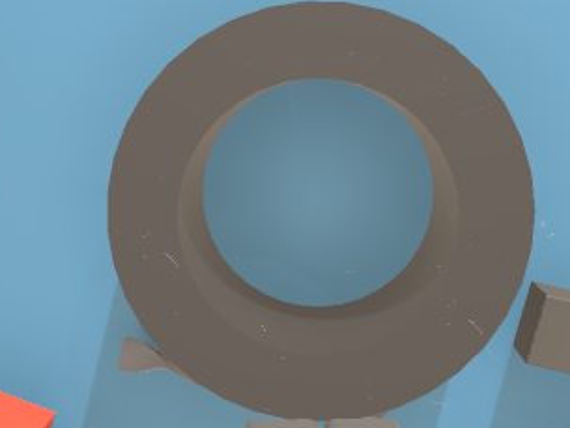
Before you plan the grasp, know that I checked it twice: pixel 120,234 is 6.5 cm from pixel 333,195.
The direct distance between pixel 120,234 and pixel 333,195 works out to 6.5 cm.
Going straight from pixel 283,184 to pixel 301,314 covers 3.7 cm.
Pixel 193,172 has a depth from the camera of 19.8 cm.
